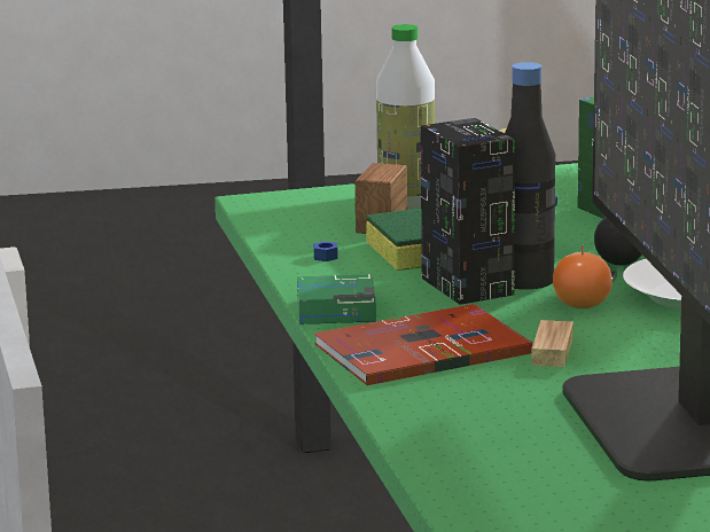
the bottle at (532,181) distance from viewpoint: 2.3 m.
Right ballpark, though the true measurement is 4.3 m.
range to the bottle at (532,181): 4.3 m.
